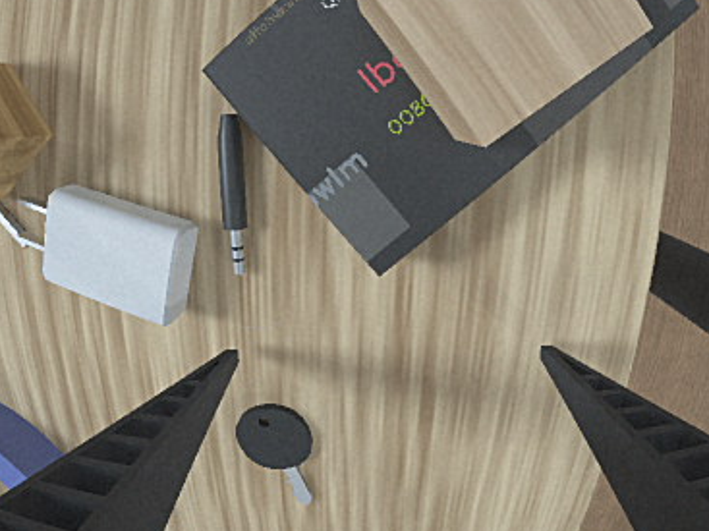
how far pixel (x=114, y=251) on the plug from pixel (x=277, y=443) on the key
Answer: 0.082 m
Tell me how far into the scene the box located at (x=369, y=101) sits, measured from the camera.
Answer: 0.109 m
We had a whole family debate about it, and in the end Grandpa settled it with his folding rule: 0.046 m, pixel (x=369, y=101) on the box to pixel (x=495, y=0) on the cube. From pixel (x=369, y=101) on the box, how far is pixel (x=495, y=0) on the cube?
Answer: 0.046 m
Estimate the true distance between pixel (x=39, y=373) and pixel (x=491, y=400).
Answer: 0.171 m
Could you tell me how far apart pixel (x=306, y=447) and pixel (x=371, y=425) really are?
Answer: 0.024 m
